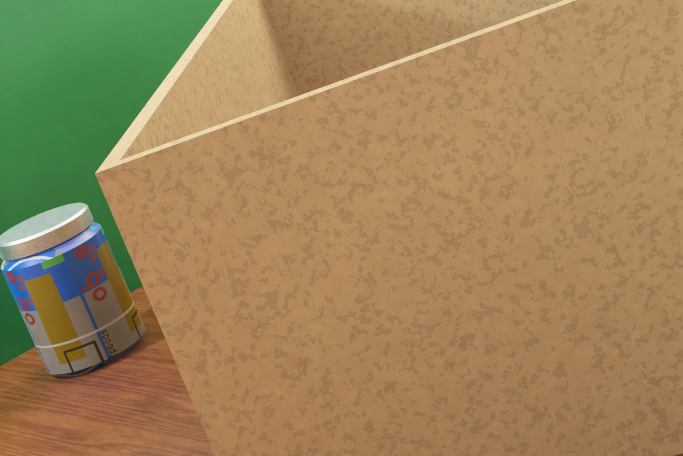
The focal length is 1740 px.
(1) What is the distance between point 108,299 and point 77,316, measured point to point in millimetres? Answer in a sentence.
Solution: The Euclidean distance from point 108,299 to point 77,316 measures 27 mm.
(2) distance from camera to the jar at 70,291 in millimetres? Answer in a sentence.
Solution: In camera coordinates, the jar at 70,291 has a depth of 1278 mm.
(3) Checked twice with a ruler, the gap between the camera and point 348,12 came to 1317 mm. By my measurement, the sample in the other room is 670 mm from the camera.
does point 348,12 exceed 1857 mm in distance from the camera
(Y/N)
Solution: N.
